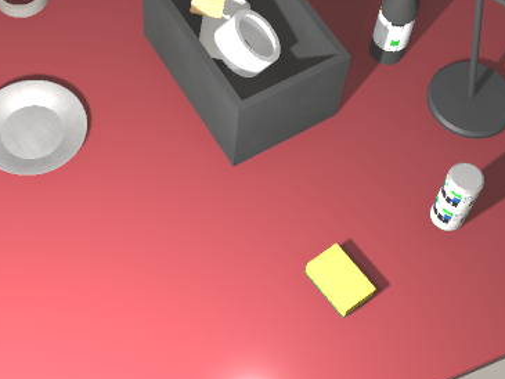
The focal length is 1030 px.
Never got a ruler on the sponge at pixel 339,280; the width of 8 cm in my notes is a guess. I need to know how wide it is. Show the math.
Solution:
Depth ≈ 153.0 cm
Opposite edges: (320, 256), (360, 304)
Size in the image = √((360 − 320)² + (304 − 256)²) = 62 px
True size = depth × size in the image / focal length = 153.0 × 62 / 1030 = 9.2 cm
